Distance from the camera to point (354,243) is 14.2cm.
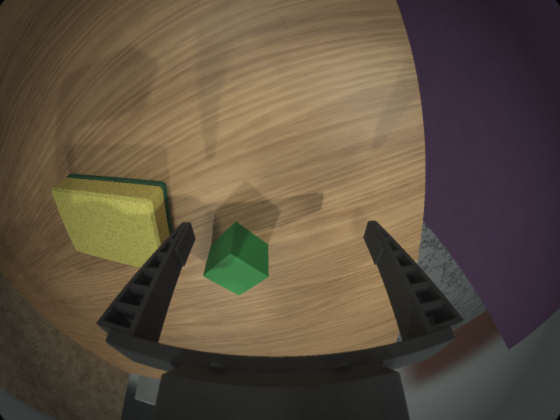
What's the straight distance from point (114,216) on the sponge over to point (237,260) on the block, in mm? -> 73 mm
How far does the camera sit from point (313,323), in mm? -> 206 mm
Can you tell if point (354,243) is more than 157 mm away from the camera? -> Nope
